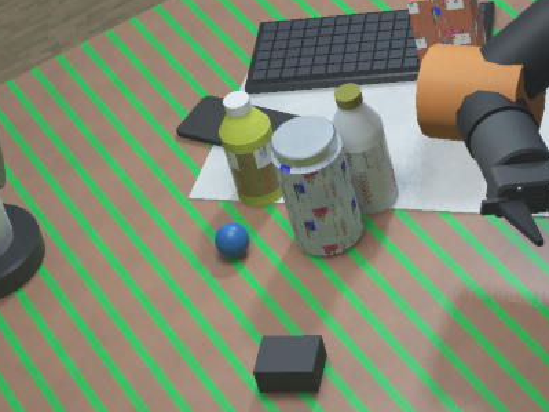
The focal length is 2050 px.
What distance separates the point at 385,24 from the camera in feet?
8.4 feet
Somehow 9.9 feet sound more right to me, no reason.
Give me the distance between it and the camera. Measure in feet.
8.4 feet
